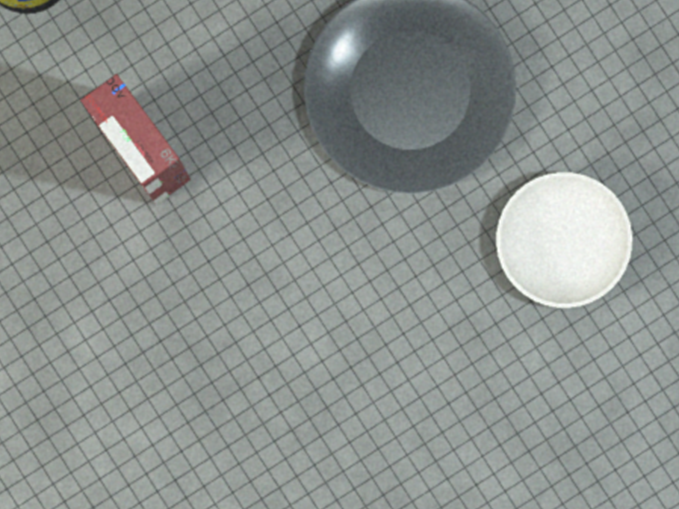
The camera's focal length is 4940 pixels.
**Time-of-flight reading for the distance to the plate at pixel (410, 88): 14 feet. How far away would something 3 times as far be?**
42 feet

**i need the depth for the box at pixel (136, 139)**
13.4 feet

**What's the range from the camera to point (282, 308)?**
14 feet

